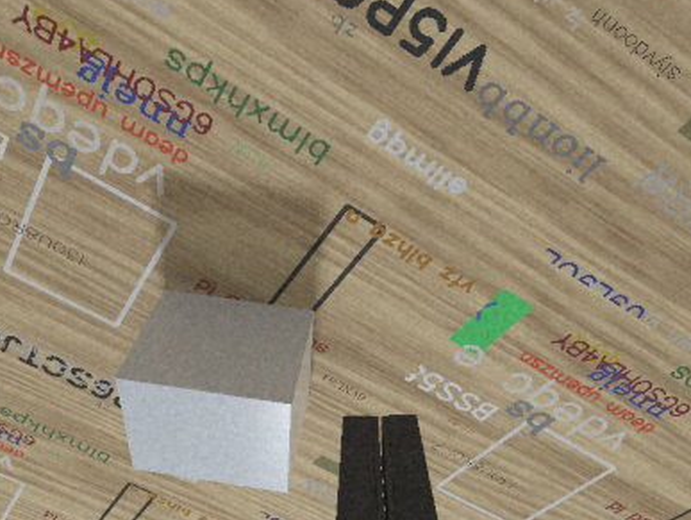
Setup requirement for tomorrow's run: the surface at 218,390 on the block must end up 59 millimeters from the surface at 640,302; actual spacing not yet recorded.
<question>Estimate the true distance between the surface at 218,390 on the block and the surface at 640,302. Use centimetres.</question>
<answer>15.7 centimetres</answer>
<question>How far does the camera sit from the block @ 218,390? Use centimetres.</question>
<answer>21.1 centimetres</answer>
